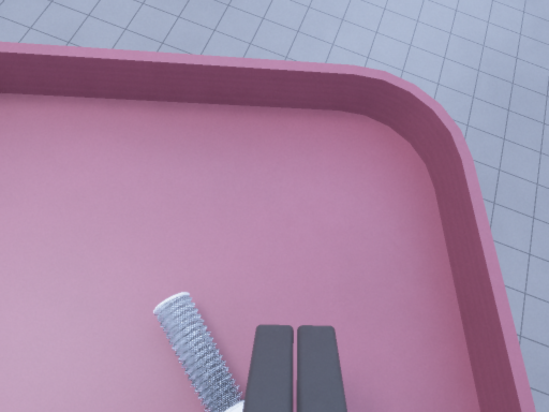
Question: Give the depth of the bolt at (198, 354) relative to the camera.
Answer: The distance between the lens and the bolt at (198, 354) is 0.145 m.

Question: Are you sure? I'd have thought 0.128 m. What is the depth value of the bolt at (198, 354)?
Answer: The bolt at (198, 354) sits 0.145 m from the camera.

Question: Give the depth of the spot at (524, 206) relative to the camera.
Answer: The distance between the lens and the spot at (524, 206) is 0.204 m.

